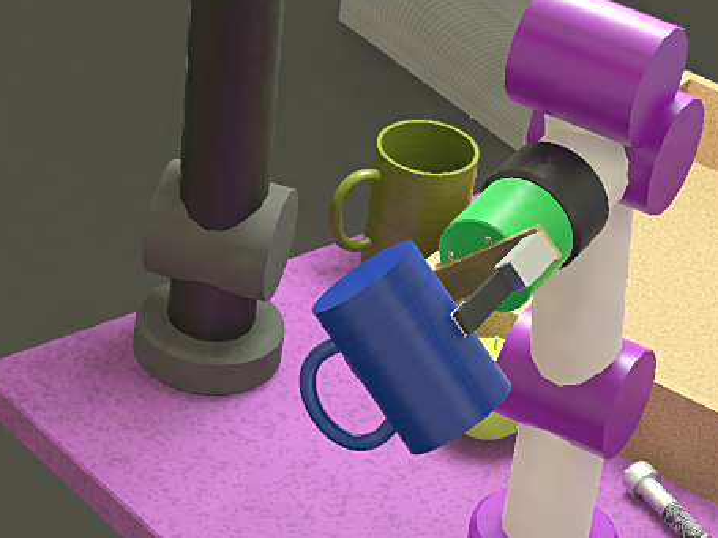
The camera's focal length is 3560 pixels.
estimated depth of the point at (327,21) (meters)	4.96
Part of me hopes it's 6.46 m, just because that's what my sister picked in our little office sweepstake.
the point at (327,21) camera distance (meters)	4.96
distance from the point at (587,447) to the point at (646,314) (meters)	0.4
